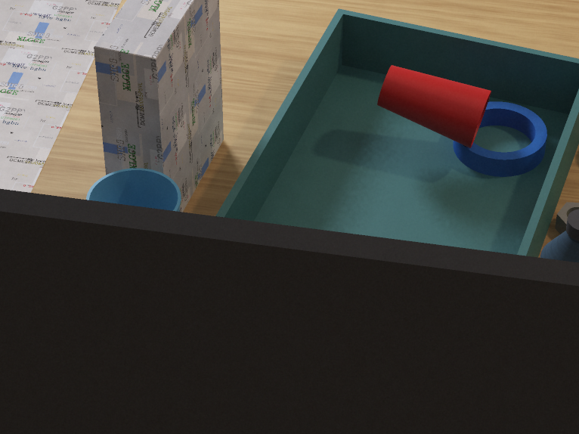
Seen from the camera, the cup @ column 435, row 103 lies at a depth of 5.7 ft.
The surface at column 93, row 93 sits 6.2 ft from the camera.
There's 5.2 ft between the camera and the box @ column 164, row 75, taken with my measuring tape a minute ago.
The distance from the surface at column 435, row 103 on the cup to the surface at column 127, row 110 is 1.1 ft.
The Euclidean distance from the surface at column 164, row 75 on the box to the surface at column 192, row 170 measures 0.6 ft.
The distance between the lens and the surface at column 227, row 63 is 6.3 ft.
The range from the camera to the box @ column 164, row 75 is 5.2 ft.
